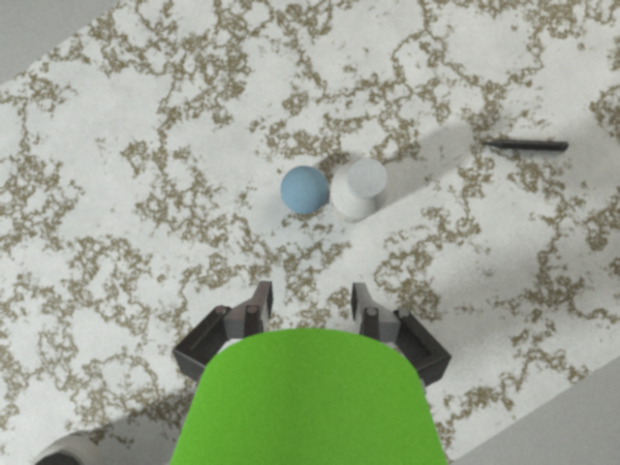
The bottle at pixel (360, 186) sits 8 in from the camera.
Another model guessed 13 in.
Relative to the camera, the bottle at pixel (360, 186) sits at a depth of 8 in.
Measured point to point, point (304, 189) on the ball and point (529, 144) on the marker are 11 in apart.
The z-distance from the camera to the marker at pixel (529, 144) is 13 in.
